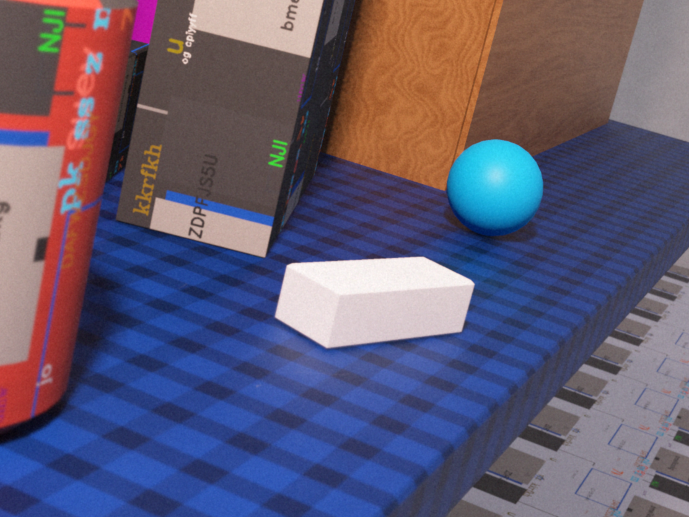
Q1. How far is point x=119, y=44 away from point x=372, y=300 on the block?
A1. 6 inches

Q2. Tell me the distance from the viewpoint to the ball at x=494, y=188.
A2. 22.7 inches

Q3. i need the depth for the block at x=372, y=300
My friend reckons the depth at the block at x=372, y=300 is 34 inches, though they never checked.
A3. 16 inches

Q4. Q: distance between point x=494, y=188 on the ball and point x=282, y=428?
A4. 10.6 inches

